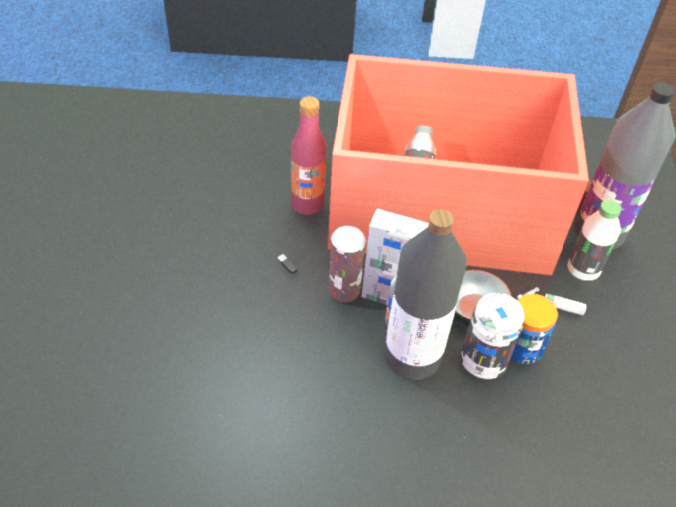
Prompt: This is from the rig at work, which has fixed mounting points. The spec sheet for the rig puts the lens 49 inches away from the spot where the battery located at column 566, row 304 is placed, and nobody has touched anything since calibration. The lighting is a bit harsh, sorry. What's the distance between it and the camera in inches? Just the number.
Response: 49

